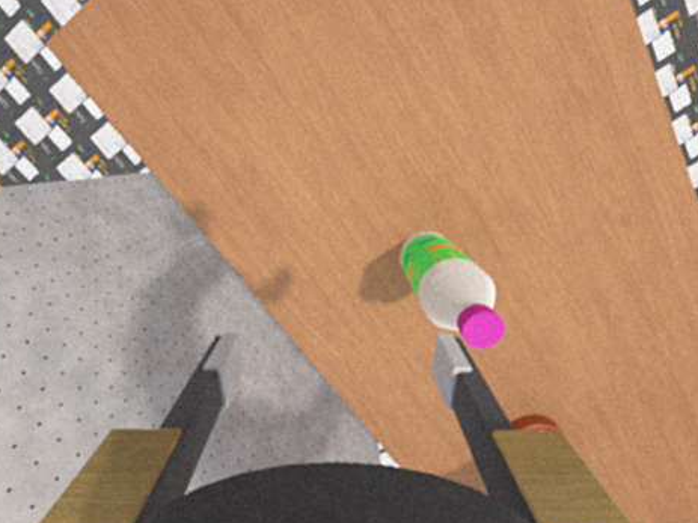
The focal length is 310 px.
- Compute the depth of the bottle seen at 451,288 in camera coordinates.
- 25.4 cm
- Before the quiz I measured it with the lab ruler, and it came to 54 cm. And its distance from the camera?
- 54 cm
